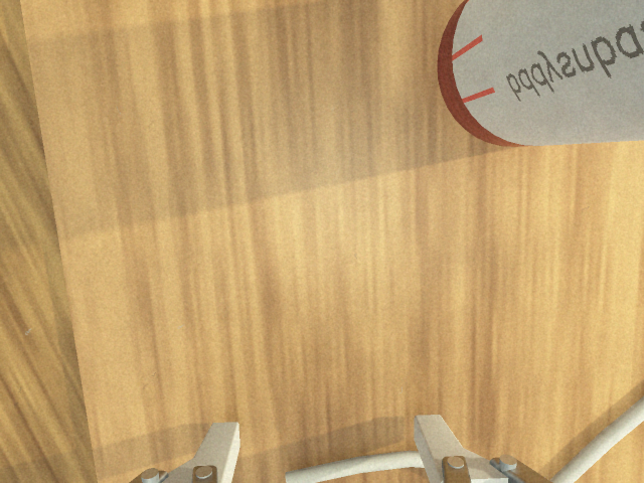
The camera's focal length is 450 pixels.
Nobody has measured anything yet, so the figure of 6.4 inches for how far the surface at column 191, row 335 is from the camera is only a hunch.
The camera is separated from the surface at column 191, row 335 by 6.1 inches.
